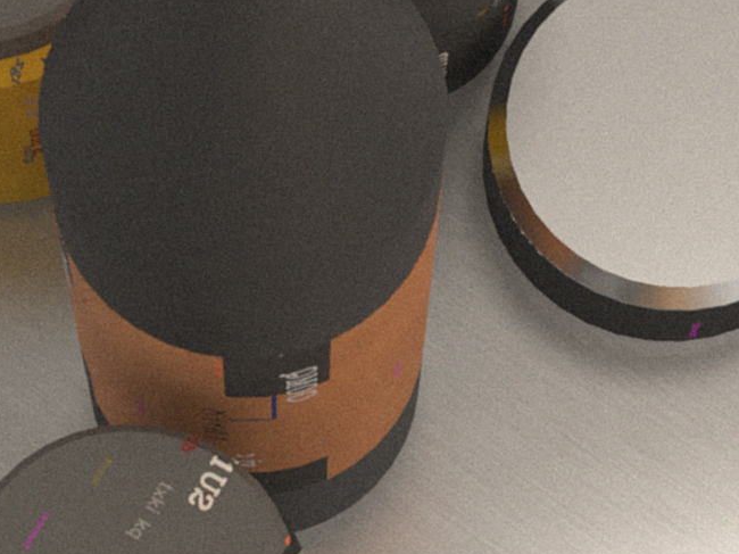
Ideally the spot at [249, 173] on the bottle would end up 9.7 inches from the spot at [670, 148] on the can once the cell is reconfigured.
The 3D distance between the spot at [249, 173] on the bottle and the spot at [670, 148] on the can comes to 8.5 inches.
